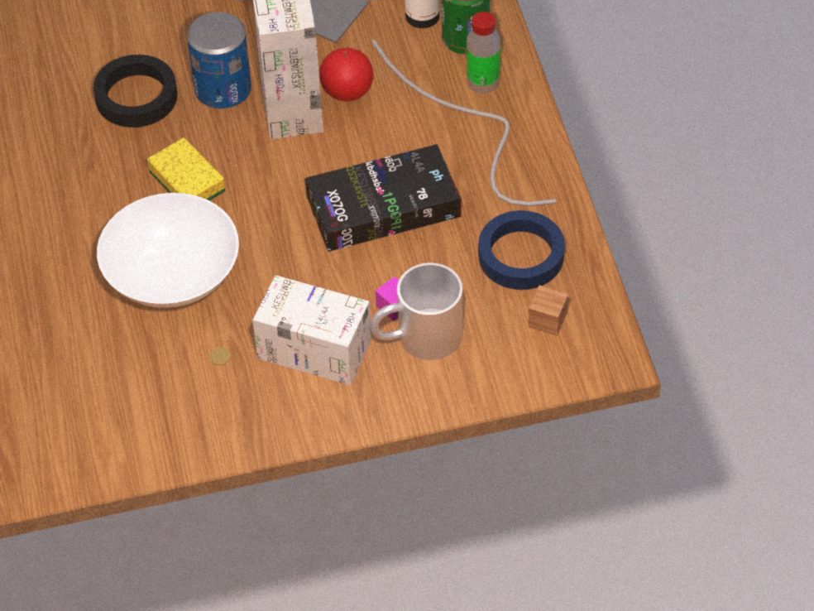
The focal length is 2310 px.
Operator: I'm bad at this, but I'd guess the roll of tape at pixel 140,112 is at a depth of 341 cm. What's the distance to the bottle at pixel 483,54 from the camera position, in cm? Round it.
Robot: 293 cm
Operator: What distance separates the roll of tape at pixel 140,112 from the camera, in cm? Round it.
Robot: 293 cm
